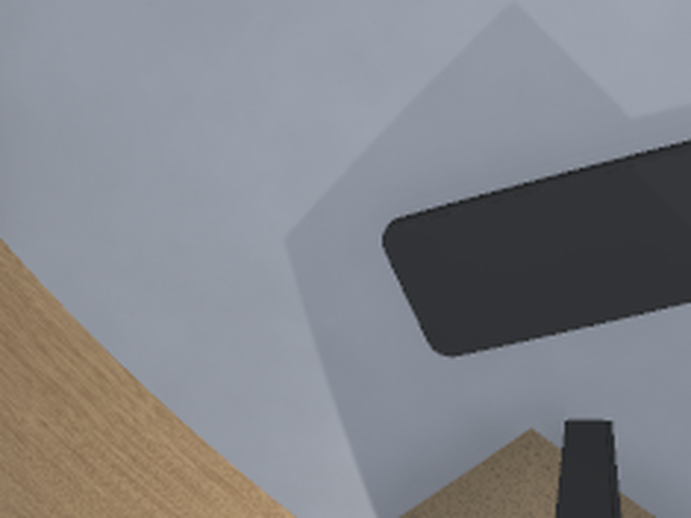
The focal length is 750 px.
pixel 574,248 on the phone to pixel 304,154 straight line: 0.124 m.
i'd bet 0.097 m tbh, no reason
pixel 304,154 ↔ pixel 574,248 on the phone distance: 0.124 m.
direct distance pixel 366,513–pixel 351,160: 0.23 m.
